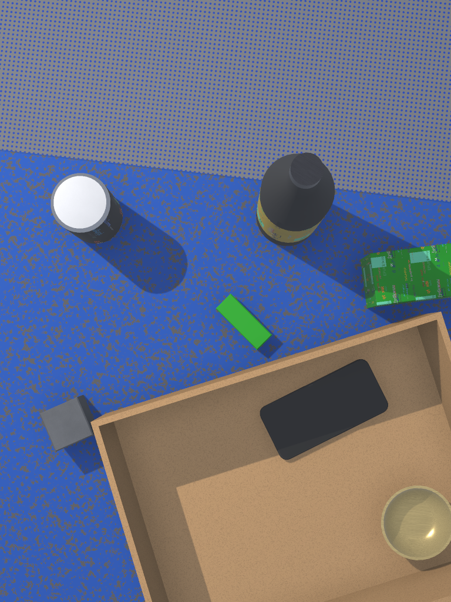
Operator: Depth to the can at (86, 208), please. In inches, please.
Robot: It's 39.8 inches away.
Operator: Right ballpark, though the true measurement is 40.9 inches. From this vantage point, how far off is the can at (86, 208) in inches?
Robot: No need to estimate: it's 40.9 inches.
